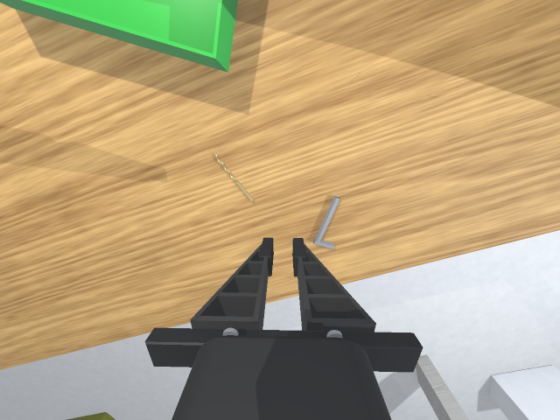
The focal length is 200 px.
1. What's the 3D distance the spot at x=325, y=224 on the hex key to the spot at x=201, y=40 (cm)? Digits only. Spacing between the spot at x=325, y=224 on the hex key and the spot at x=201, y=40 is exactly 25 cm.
25
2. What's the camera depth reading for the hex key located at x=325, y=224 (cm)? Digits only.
27
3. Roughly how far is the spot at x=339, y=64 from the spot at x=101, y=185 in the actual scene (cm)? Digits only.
32.8
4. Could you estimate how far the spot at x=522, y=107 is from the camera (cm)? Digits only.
22.1
